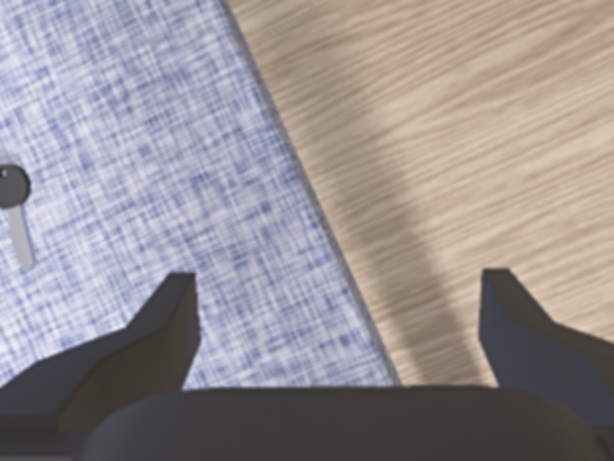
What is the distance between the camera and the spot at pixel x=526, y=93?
Depth: 951mm.
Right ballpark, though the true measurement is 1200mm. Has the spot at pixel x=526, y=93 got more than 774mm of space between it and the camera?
Yes.
